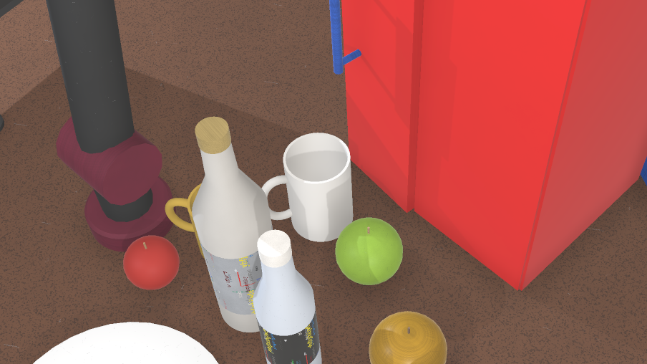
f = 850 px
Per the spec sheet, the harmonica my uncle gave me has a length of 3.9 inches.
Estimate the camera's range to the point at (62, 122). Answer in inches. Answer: 47.2 inches
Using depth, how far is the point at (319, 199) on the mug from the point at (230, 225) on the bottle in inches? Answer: 7.2 inches
